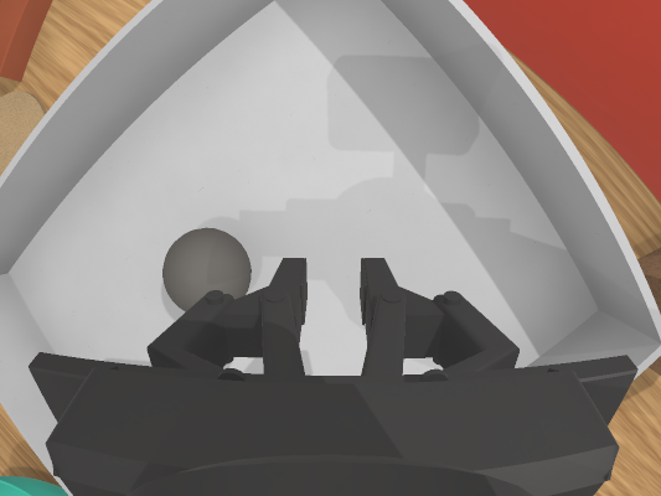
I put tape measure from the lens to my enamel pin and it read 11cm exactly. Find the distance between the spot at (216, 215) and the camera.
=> ~21cm
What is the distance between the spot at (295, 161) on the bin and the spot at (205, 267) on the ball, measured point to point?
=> ~7cm
